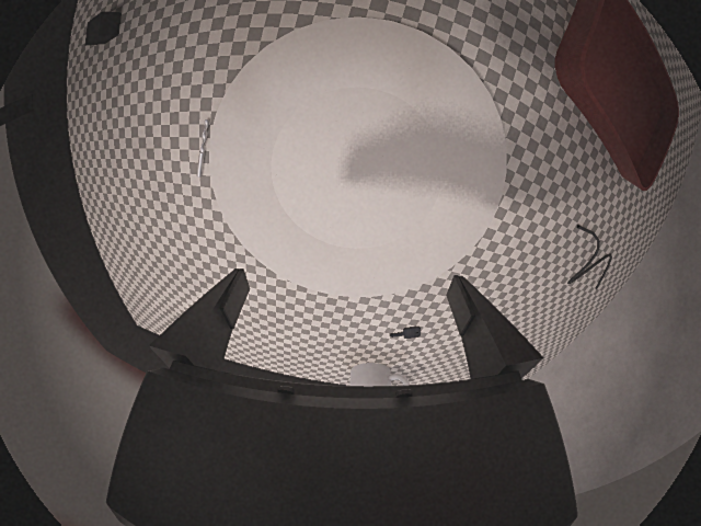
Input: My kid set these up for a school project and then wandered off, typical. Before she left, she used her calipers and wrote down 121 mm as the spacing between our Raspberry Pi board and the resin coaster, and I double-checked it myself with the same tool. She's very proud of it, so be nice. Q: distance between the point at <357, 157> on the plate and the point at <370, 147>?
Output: 13 mm
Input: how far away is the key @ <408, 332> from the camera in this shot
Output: 316 mm
